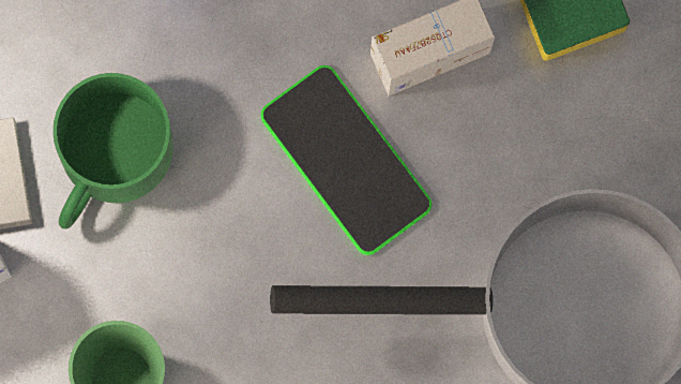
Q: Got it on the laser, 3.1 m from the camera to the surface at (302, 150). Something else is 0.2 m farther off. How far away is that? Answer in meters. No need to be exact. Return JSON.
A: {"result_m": 3.3}
